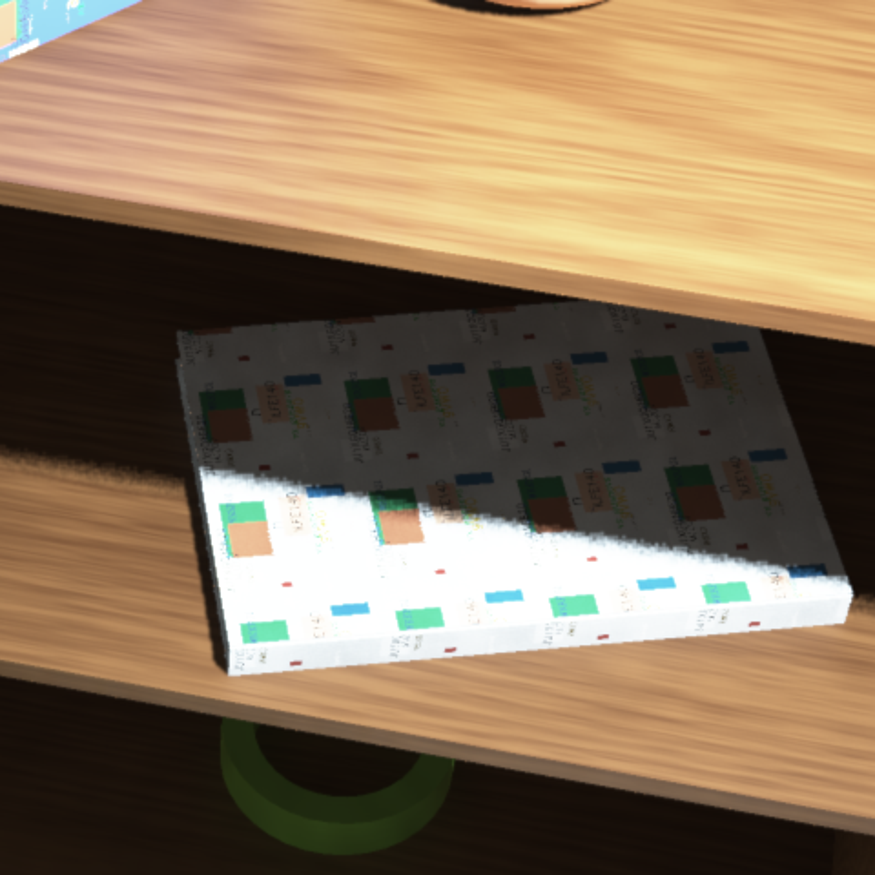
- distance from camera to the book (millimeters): 1071
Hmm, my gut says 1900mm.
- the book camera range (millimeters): 1071
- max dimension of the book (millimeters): 226
